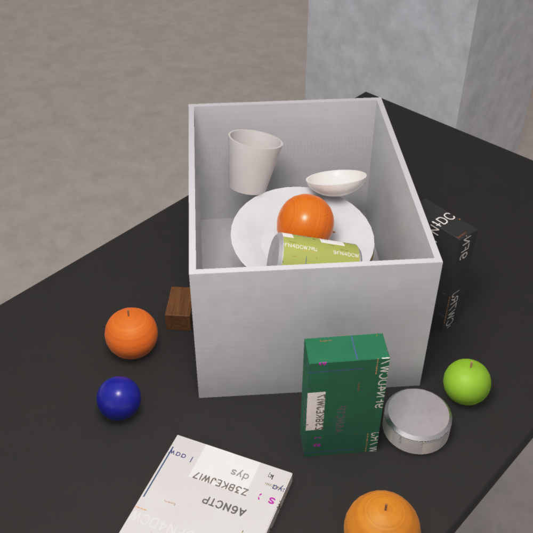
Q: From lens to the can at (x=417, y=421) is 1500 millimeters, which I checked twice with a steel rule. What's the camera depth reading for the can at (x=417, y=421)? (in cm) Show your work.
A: Depth = 150.0 cm (from the question)
So the depth is 150.0 cm.
